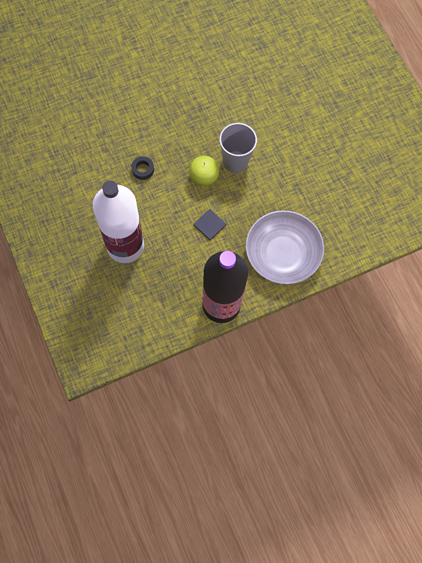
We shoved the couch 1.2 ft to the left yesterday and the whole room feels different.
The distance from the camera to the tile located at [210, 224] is 5.4 ft.
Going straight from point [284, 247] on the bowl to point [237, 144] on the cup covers 0.9 ft.
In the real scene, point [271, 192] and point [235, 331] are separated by 2.7 ft, point to point.
